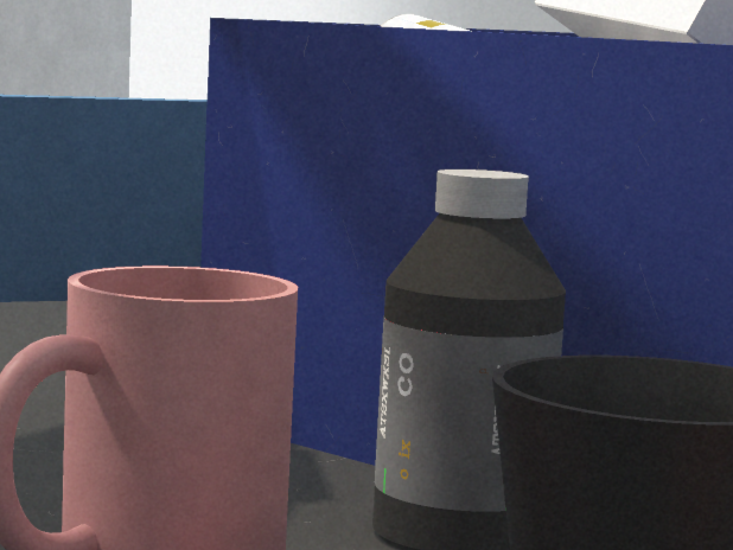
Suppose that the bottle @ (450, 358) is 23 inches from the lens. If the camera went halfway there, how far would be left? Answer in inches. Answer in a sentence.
That comes to 11.5 inches.
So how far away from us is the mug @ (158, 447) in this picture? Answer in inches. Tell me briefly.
19.6 inches from the camera.
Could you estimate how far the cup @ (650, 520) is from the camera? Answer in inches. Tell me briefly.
17.9 inches from the camera.
